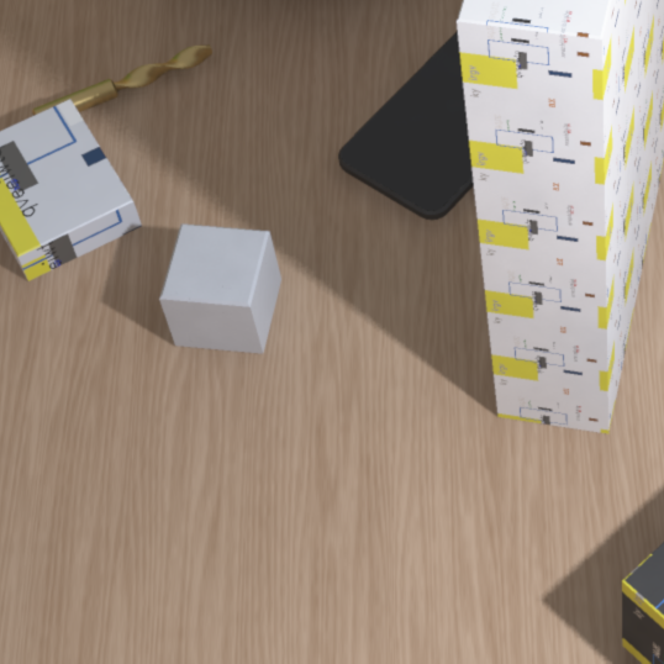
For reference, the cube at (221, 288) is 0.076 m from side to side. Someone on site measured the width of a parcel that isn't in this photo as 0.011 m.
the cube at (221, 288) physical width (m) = 0.076
